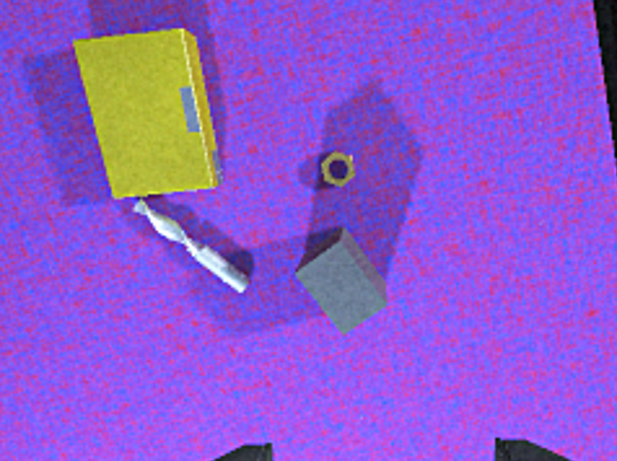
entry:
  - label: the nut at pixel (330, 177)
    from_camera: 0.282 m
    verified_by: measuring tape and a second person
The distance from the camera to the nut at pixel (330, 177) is 0.282 m.
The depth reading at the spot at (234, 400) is 0.322 m.
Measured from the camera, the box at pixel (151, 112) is 0.274 m away.
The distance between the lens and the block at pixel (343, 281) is 0.259 m.
